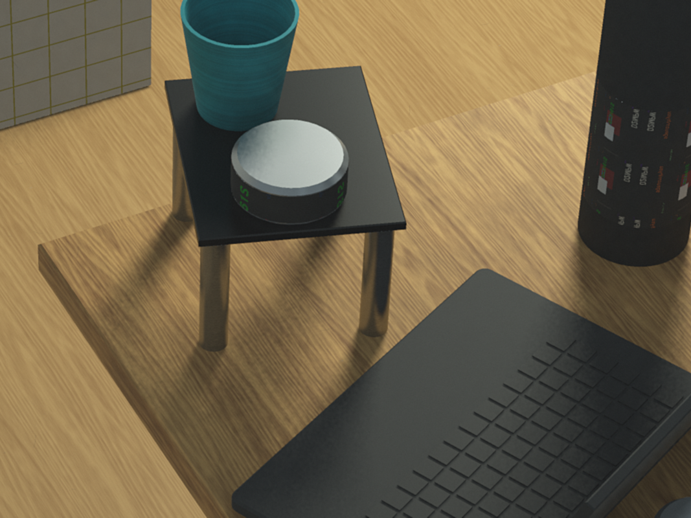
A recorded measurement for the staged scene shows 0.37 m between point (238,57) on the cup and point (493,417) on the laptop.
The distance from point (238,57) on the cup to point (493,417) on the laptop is 0.37 m.
